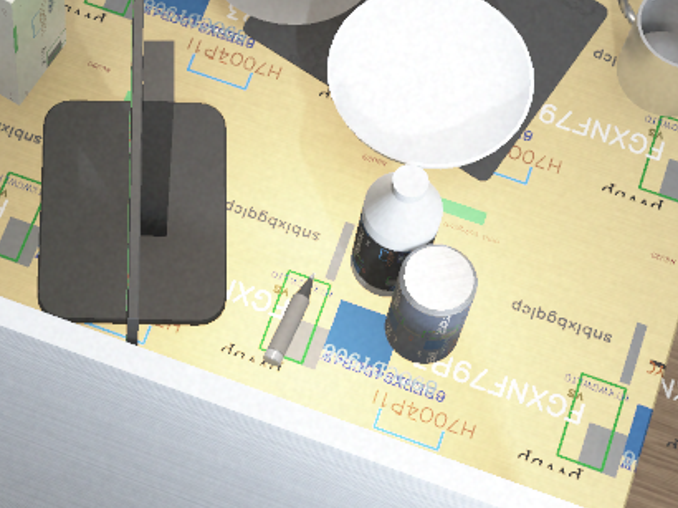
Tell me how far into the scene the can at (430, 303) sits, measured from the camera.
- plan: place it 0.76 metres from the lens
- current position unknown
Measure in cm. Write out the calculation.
Actual size ≈ 6.2 cm
Edges: (394, 292), (465, 315)
Apparent size = √((465 - 394)² + (315 - 292)²) = 75 px
Focal length ≈ 2270 px
Distance = focal length × actual size / apparent size = 2270 × 6.2 / 75 = 187.7 cm
